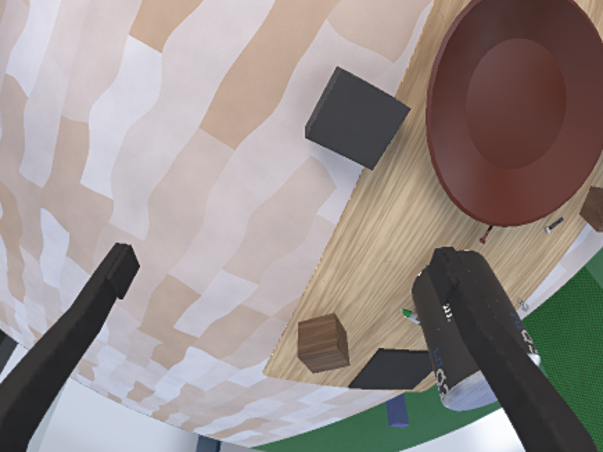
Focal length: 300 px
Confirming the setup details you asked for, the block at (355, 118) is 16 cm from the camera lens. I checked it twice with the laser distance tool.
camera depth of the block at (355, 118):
16 cm
